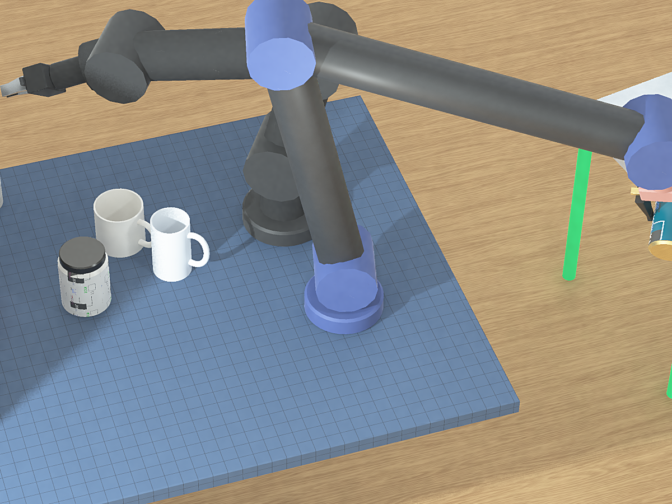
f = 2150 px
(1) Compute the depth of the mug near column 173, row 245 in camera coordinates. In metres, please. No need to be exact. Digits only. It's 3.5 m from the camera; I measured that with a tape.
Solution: 3.5
